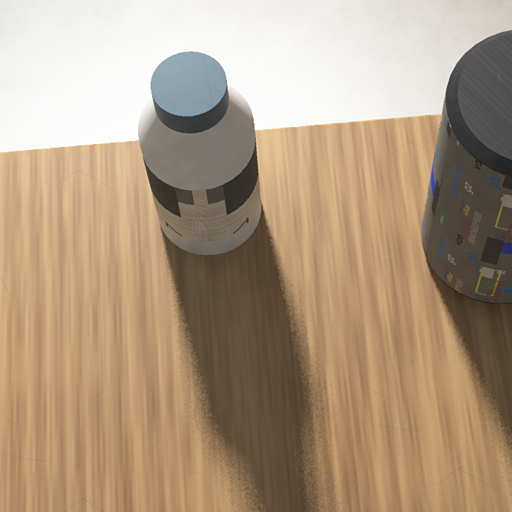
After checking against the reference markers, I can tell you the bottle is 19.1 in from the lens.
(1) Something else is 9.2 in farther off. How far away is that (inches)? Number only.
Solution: 28.3
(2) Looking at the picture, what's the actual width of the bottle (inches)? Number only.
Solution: 1.8
